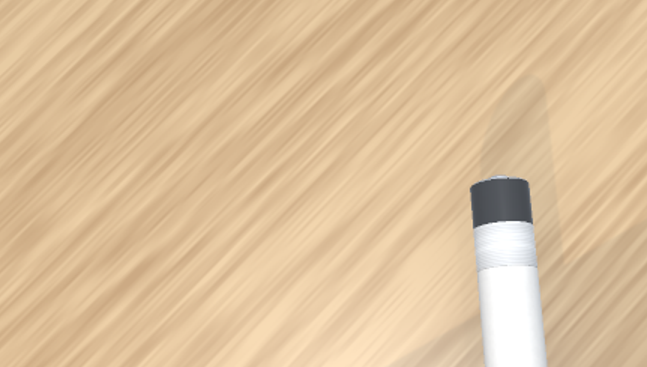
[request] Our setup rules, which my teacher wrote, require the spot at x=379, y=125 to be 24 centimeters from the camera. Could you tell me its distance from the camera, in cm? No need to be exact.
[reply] 17
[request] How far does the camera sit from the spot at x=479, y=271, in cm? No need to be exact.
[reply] 16
